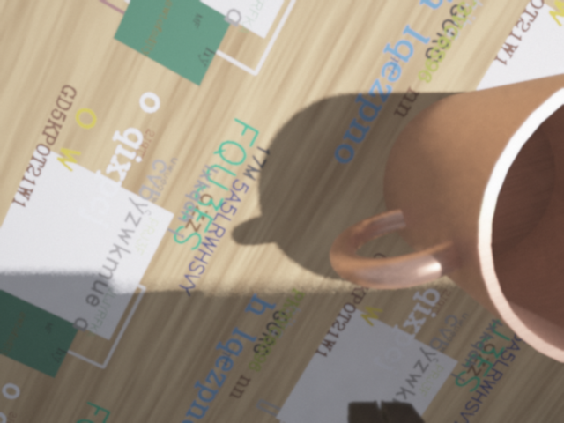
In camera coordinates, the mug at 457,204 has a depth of 5 inches.
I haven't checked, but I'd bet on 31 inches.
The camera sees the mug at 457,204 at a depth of 5 inches.
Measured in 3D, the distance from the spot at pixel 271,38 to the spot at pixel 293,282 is 5 inches.
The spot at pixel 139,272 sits 8 inches from the camera.
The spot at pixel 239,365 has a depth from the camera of 9 inches.
